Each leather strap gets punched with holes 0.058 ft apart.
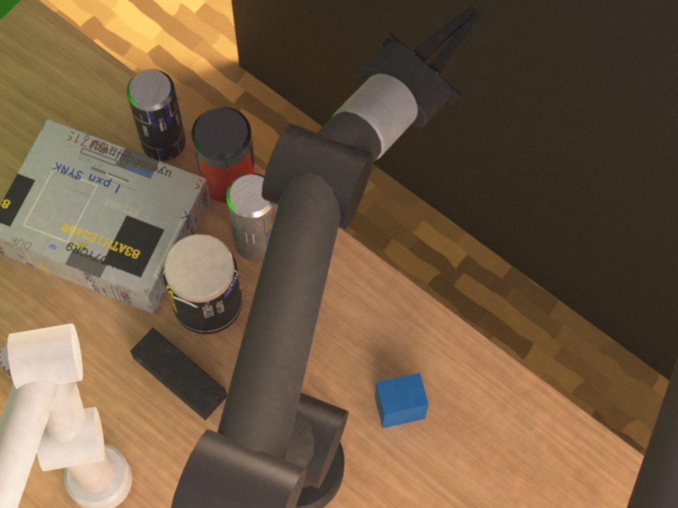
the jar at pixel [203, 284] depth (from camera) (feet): 4.5
